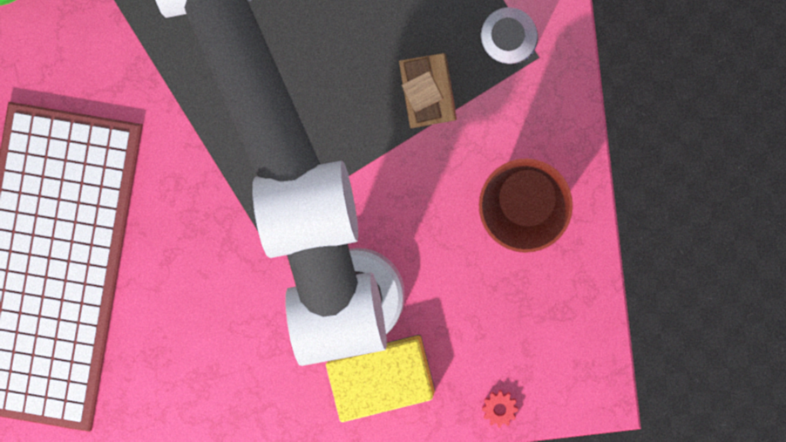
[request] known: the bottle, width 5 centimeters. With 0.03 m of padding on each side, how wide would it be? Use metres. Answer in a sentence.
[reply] Going by the figure you gave, it's 0.11 m.
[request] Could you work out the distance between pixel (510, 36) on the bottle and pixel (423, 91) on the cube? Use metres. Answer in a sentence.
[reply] I get 0.12 m.
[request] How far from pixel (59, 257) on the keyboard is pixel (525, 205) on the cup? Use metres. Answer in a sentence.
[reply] It comes to 0.44 m.
